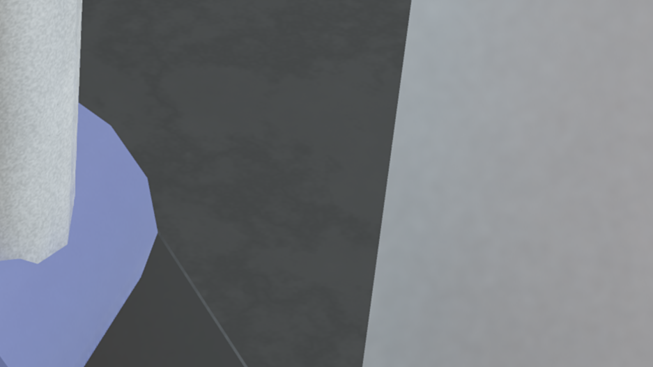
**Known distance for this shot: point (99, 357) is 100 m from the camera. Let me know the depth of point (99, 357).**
Roughly 100.1 centimeters. The 100 m figure must have the wrong number or unit.

